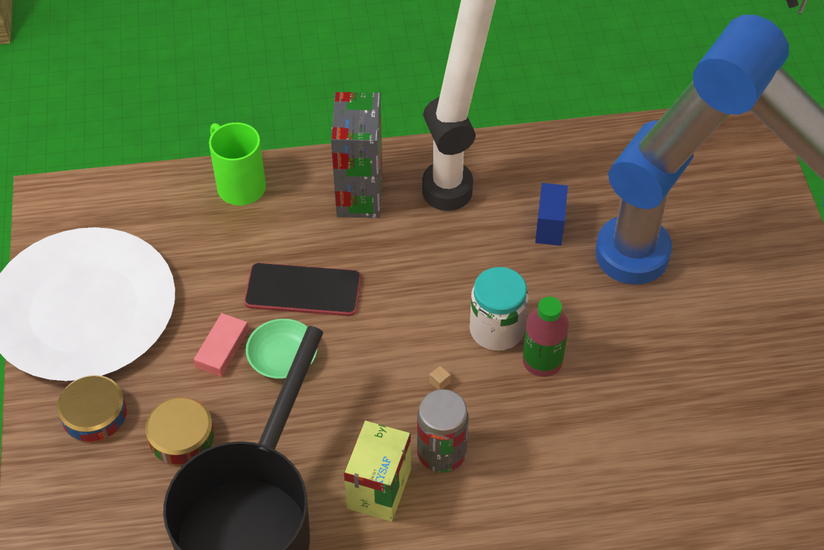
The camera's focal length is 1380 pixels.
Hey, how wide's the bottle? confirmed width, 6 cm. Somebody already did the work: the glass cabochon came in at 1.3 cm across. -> 6 cm
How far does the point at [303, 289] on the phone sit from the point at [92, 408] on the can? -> approximately 38 cm
